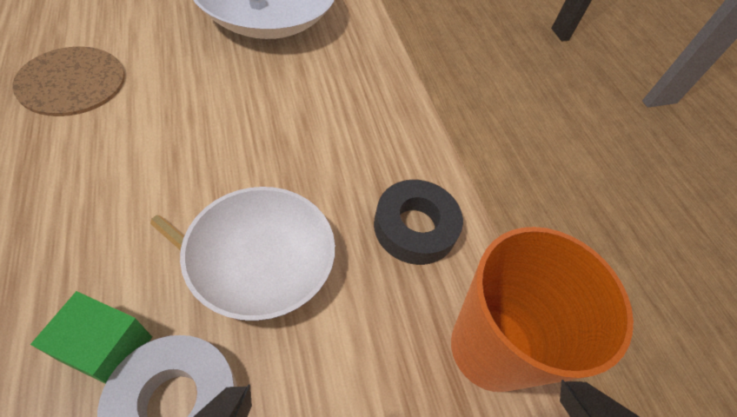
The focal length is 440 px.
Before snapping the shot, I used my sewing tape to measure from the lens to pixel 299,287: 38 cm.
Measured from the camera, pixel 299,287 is 38 cm away.
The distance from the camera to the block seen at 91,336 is 30.7 cm.
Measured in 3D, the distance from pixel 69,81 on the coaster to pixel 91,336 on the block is 32.4 cm.
